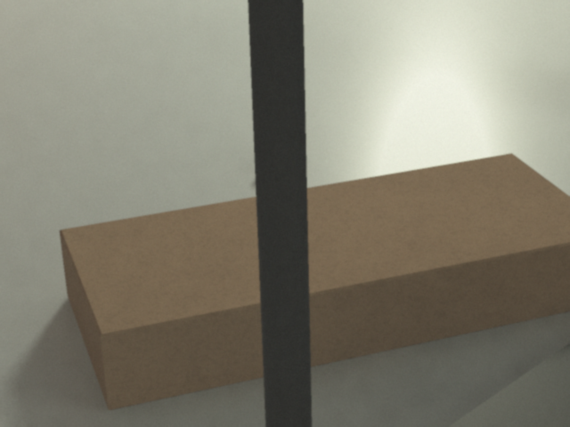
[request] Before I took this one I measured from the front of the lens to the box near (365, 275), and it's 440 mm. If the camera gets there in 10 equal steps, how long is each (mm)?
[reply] That would be 44 mm.
